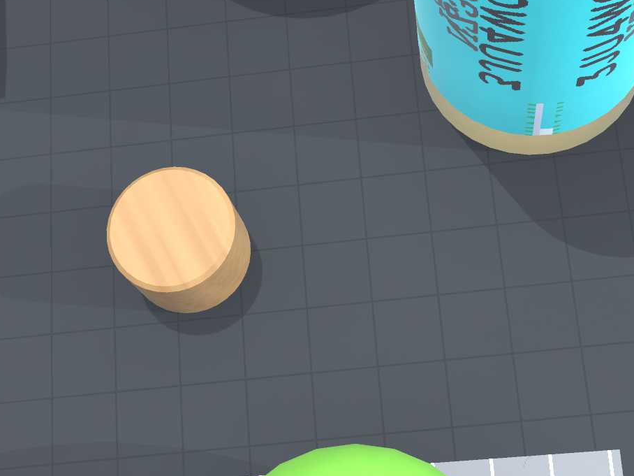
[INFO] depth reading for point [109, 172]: 0.36 metres
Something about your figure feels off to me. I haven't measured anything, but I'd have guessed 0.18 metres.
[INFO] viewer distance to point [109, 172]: 0.36 metres
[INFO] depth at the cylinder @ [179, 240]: 0.32 metres
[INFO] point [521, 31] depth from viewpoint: 0.27 metres
